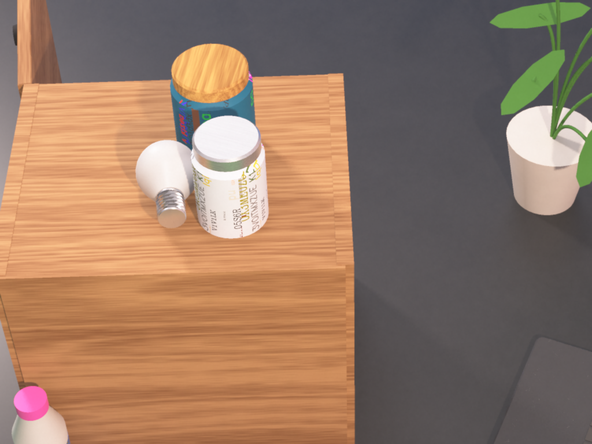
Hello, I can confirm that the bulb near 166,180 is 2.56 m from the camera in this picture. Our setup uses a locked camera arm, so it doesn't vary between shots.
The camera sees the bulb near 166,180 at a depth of 2.56 m.
